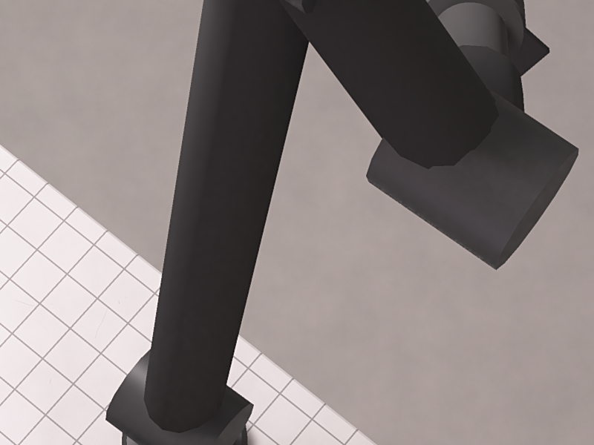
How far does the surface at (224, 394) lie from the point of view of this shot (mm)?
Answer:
1263mm
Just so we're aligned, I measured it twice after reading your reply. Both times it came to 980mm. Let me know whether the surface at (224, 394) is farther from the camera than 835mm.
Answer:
Yep
